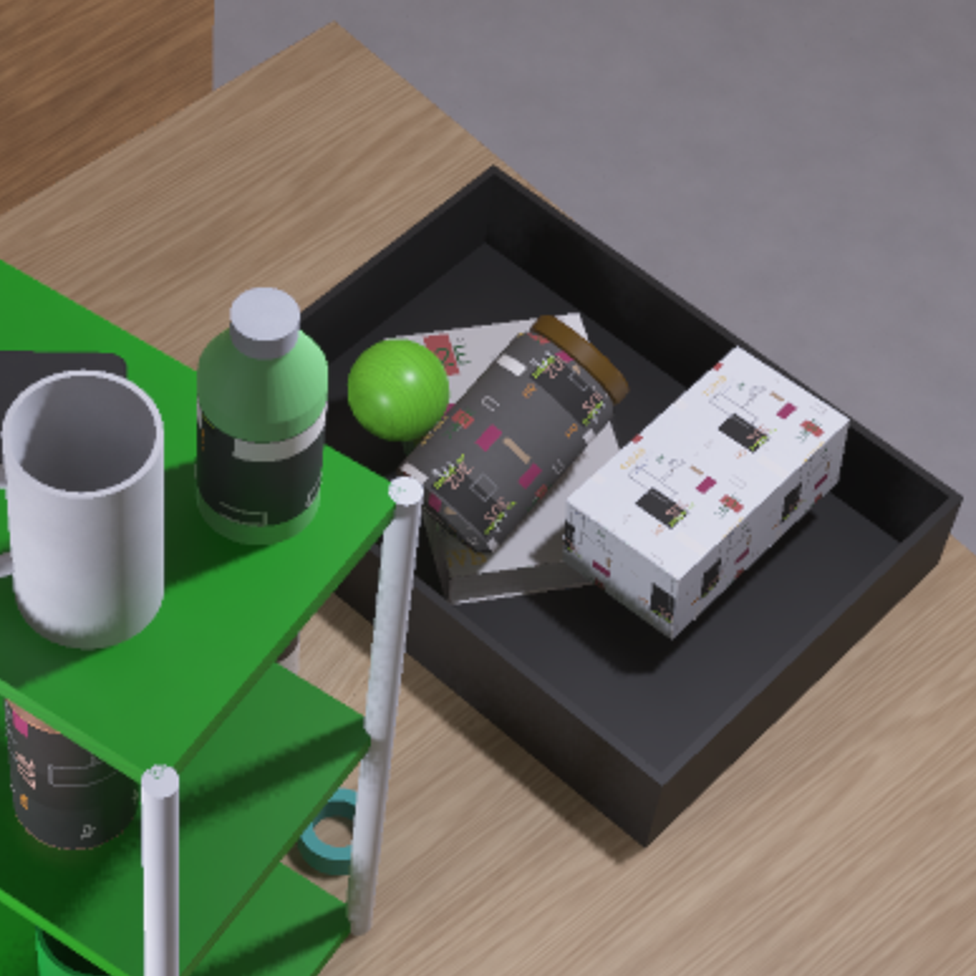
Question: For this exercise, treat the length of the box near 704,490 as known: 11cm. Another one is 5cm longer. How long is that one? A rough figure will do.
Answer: 16cm

